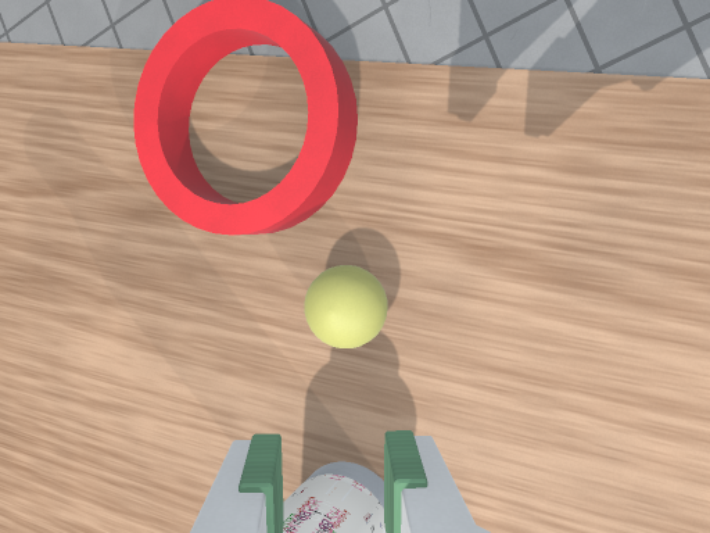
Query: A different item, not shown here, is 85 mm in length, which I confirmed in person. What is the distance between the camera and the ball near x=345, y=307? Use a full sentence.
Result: Measured from the camera, the ball near x=345, y=307 is 234 mm away.
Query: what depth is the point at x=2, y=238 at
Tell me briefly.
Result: The point at x=2, y=238 is at a depth of 341 mm.
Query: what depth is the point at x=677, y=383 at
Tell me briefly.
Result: The point at x=677, y=383 is at a depth of 228 mm.
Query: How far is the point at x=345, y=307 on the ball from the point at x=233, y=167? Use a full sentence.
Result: A string stretched from the point at x=345, y=307 on the ball to the point at x=233, y=167 would measure 100 mm.
